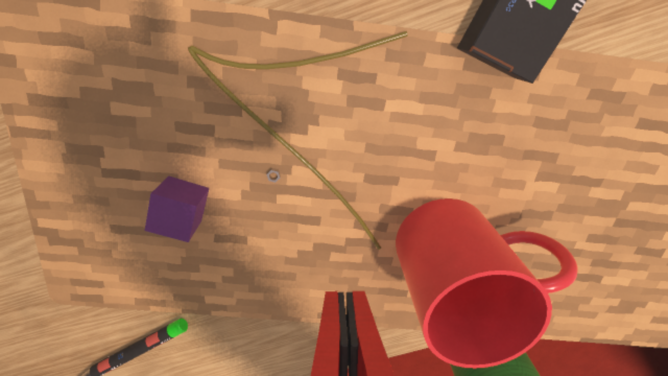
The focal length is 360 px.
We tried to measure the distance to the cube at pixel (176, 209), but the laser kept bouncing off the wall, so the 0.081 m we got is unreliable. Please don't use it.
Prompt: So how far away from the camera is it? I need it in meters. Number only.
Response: 0.269

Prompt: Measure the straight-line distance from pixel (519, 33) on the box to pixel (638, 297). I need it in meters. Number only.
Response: 0.305

